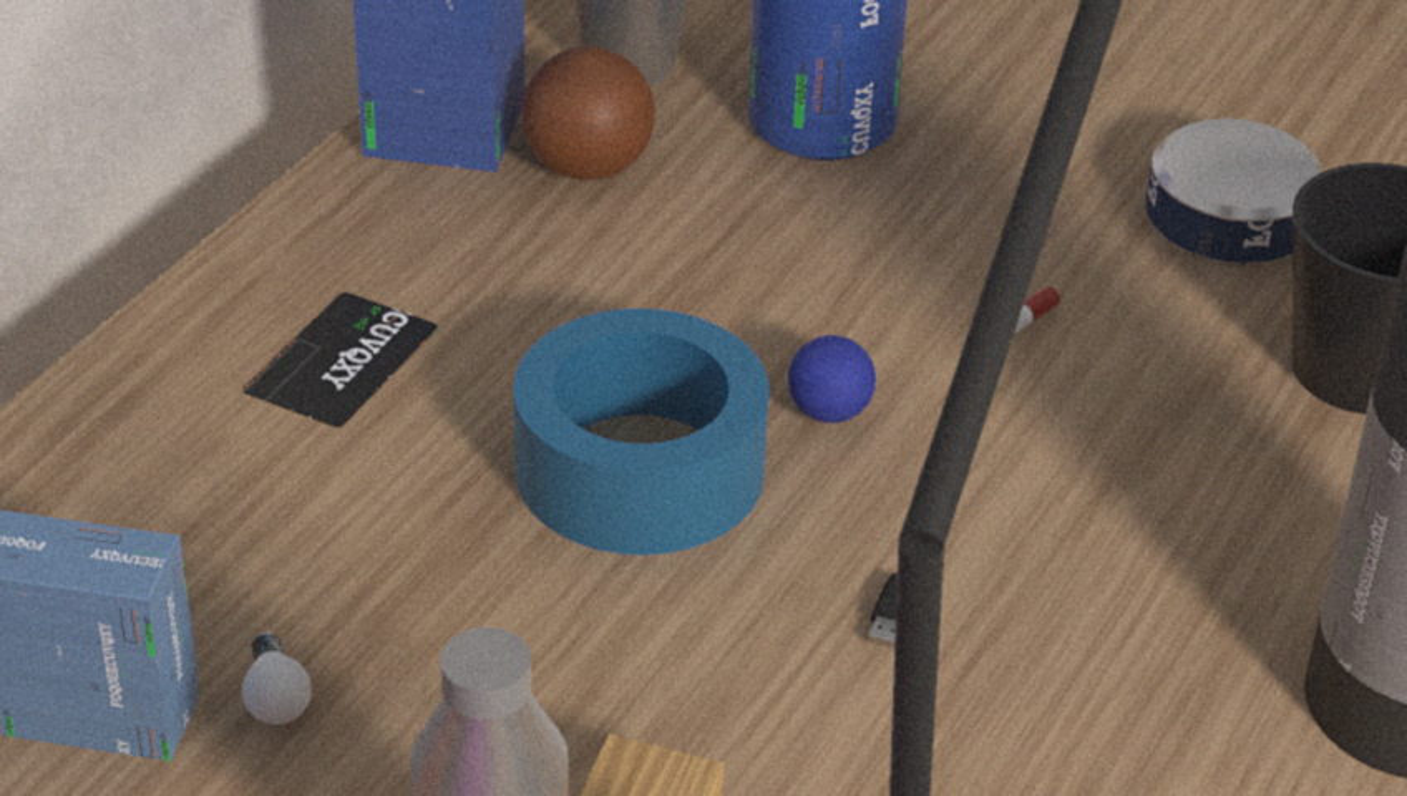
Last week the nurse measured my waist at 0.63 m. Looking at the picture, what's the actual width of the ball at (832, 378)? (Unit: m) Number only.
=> 0.04
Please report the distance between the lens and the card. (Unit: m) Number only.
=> 1.28
